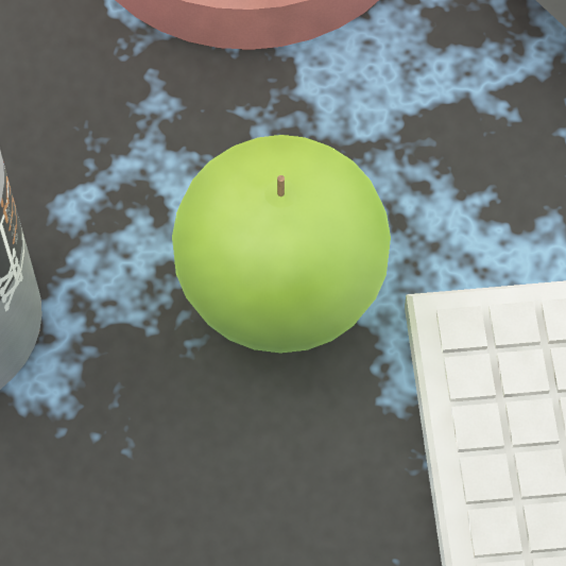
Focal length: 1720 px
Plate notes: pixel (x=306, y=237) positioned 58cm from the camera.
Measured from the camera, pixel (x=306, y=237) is 58cm away.
